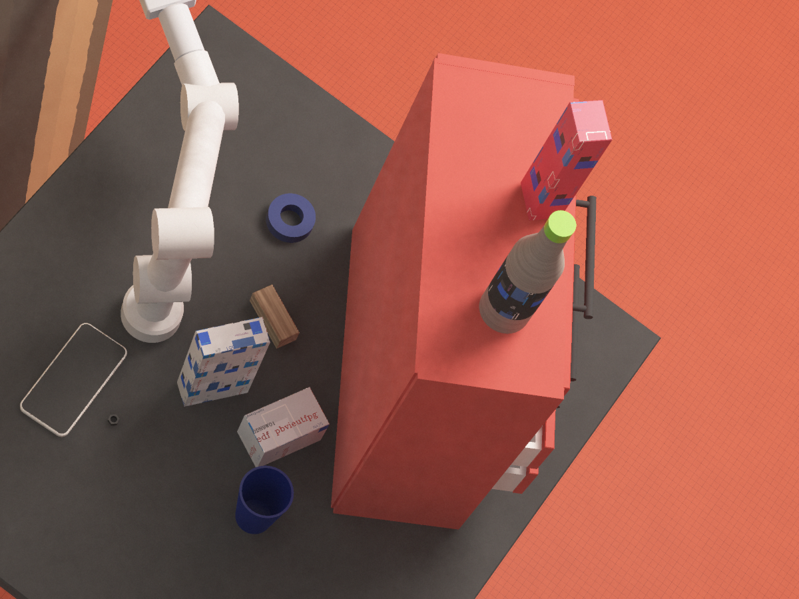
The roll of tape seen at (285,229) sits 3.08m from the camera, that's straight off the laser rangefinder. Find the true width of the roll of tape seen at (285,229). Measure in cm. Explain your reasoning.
Distance ~ 308.0 cm (given)
Opposite edges: (268, 209), (312, 226)
Size in the image = sqrt((312 - 268)**2 + (226 - 209)**2) = 47 px
Focal length ~ 2280 px
Real size = distance * size in the image / focal length = 308.0 * 47 / 2280 = 6.3 cm
